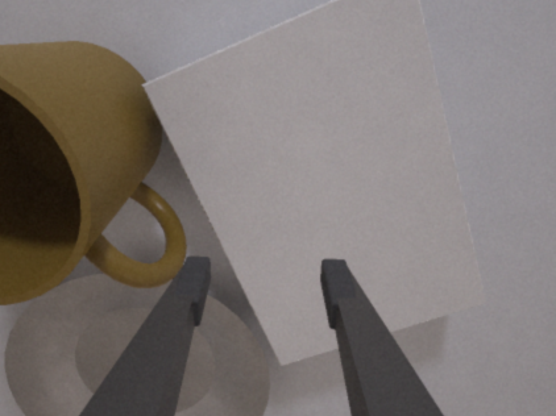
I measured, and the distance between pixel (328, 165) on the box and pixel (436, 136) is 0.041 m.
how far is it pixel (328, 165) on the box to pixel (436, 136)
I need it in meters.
0.041

